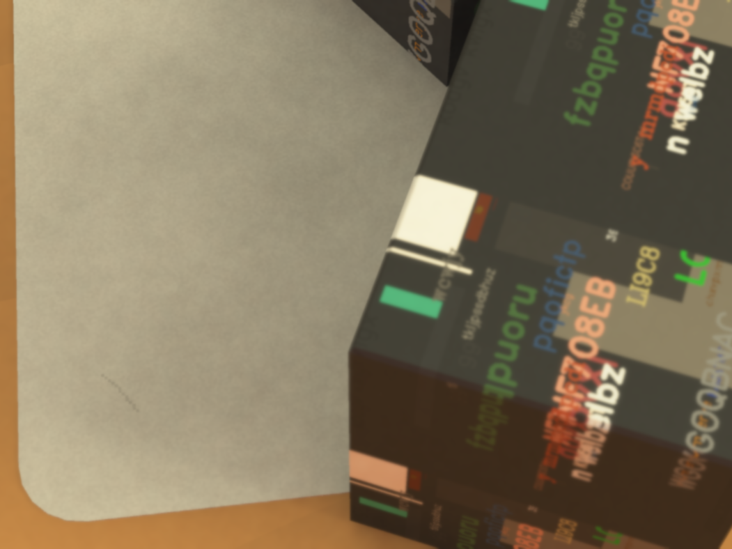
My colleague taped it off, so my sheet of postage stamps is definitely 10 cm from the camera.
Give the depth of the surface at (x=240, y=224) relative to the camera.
34.1 cm
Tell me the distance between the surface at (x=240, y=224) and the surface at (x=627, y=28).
10.5 cm
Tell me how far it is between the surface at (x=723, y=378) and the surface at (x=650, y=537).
4 cm
